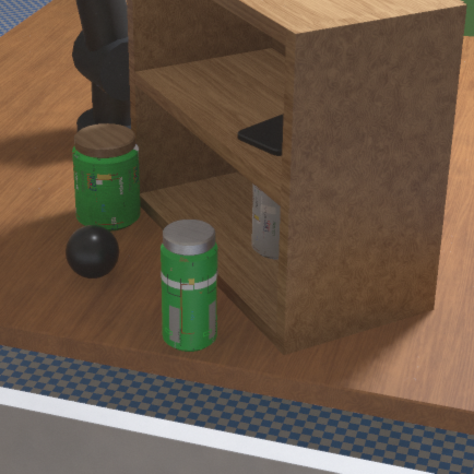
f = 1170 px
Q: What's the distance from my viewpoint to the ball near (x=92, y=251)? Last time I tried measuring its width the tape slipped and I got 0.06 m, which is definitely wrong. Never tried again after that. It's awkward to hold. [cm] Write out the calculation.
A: Real size ≈ 6.1 cm
Endpoints: (66, 251), (118, 251)
Size in the image = 118 - 66 = 52 px
Depth = focal length · real size / size in the image = 1170 · 6.1 / 52 = 137.2 cm
